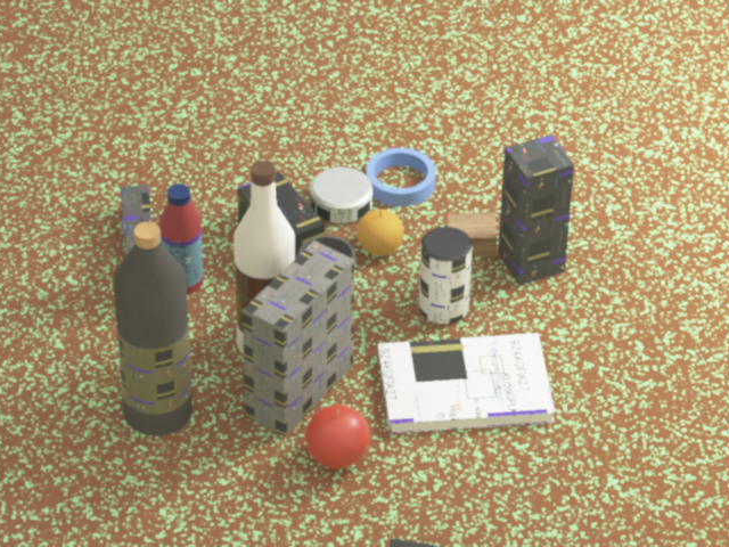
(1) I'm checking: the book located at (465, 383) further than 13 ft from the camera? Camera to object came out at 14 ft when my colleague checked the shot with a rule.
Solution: yes
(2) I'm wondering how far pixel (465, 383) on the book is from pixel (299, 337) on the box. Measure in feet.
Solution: 1
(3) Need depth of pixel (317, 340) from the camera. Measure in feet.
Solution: 14
